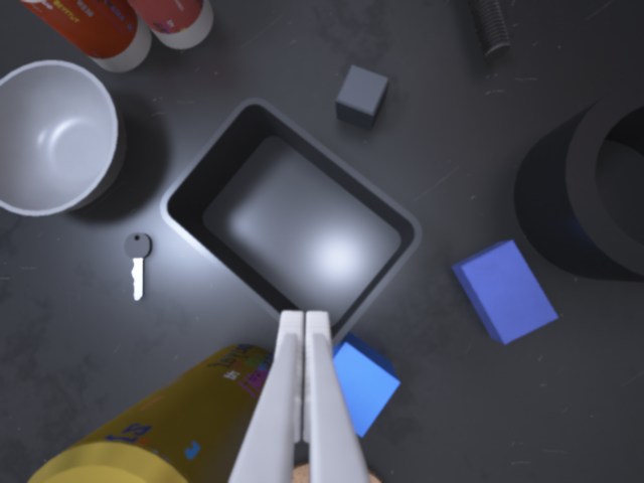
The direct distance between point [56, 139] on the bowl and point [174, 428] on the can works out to 23.5 cm.
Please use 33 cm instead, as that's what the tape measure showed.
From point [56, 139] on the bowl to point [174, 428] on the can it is 33 cm.
